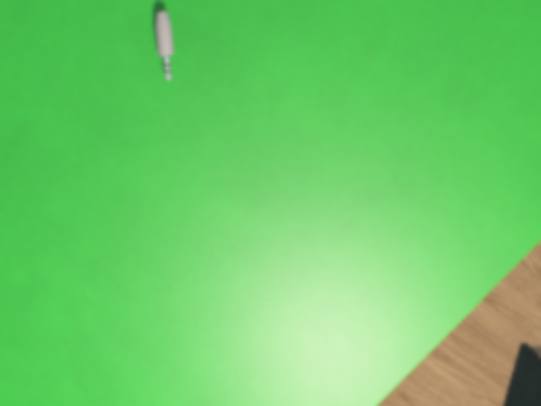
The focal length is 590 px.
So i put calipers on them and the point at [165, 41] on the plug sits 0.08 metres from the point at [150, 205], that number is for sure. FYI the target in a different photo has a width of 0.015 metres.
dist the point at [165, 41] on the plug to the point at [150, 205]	0.08 metres
